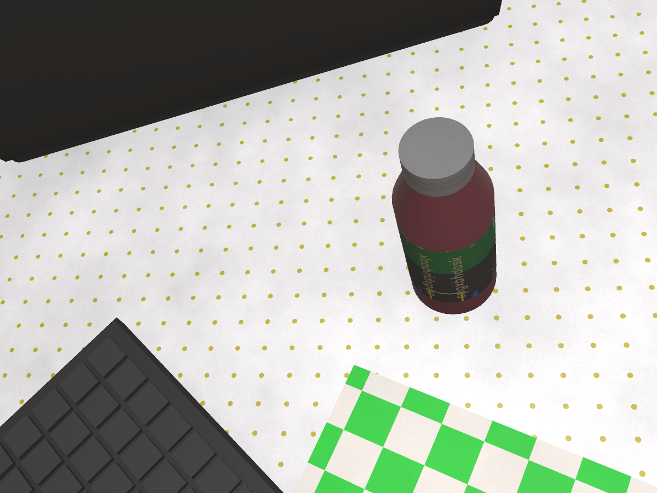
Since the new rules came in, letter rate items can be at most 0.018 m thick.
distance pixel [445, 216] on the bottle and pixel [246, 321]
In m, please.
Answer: 0.147 m
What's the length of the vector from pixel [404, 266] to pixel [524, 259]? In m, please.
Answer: 0.063 m
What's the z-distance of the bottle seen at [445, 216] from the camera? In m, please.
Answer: 0.313 m
